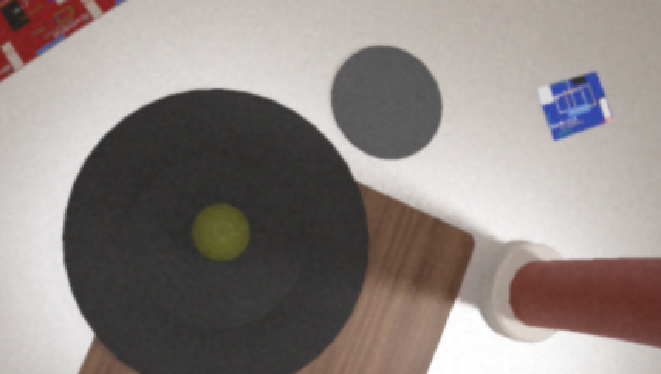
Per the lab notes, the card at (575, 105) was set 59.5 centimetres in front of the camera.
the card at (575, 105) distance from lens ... 59.5 centimetres.
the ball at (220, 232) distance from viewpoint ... 44.1 centimetres.
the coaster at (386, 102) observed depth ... 53.5 centimetres.
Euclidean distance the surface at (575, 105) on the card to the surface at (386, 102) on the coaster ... 20.7 centimetres.
